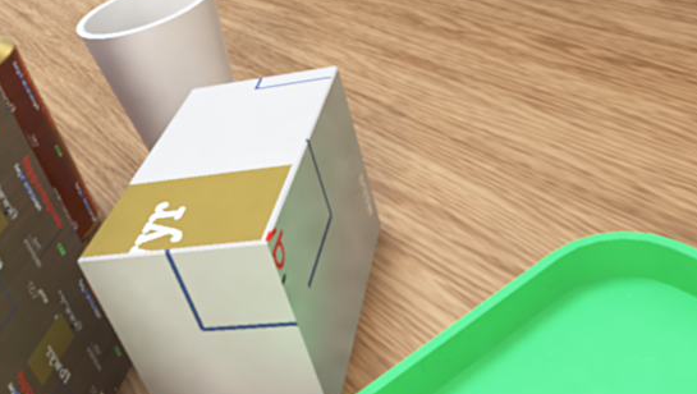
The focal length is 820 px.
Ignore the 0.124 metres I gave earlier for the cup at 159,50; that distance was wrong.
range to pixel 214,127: 0.324 metres
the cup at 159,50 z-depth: 0.404 metres
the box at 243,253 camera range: 0.252 metres
